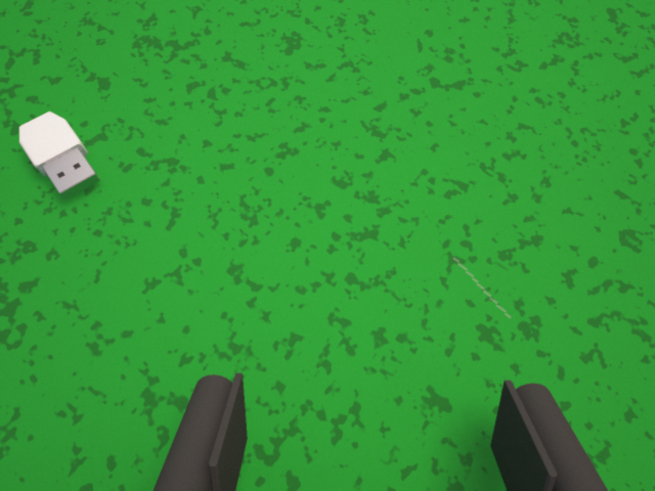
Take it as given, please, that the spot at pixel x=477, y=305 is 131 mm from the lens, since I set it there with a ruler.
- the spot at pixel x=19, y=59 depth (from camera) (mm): 156
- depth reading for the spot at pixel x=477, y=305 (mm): 131
